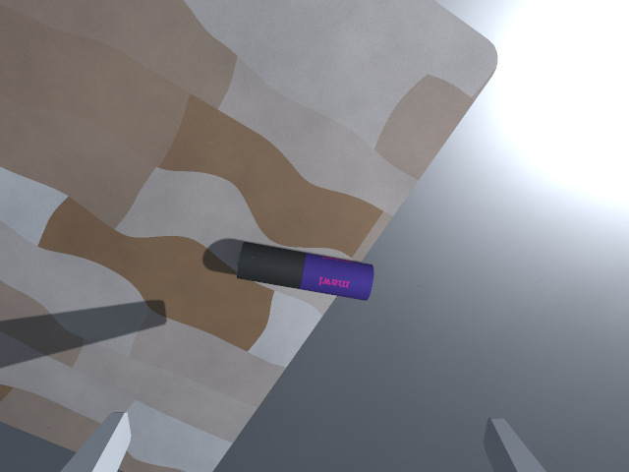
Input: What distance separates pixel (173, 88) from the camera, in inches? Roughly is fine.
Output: ~8 inches
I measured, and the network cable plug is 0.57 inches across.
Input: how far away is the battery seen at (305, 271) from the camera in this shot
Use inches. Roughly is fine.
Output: ~9 inches
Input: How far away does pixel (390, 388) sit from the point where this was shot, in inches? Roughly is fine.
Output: ~11 inches
